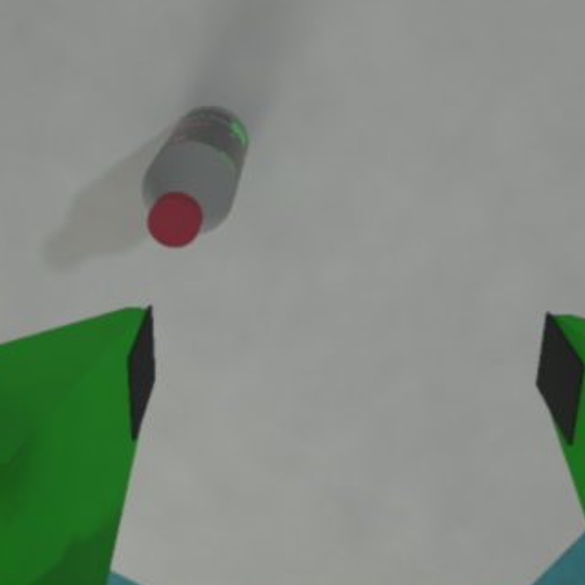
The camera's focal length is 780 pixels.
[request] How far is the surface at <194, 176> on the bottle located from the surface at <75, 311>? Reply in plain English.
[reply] Somewhere around 0.259 m.
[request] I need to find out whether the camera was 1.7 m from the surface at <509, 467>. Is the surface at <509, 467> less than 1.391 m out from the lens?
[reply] yep
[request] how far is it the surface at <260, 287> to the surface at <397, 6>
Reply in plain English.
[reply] Approximately 0.255 m.
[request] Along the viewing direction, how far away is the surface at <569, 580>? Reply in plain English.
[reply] I'd say 1.614 m.
